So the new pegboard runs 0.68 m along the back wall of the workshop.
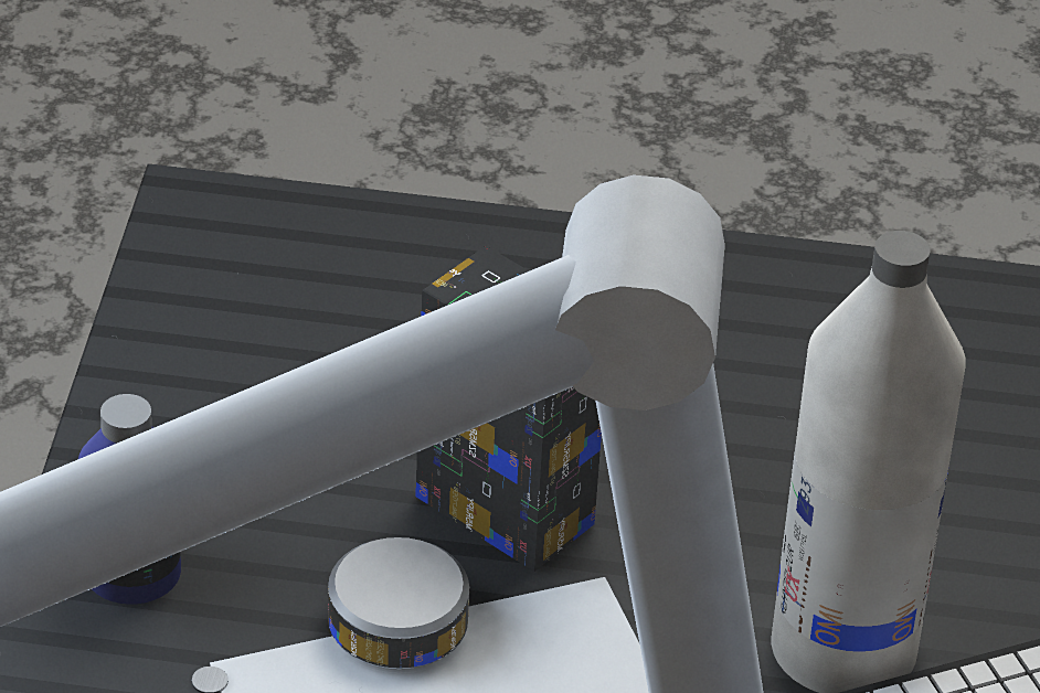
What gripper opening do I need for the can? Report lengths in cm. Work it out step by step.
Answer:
Depth ≈ 217.3 cm
Opposite edges: (328, 603), (468, 603)
Apparent size = 468 − 328 = 140 px
Focal length ≈ 3640 px
Actual size = depth × apparent size / focal length = 217.3 × 140 / 3640 = 8.4 cm
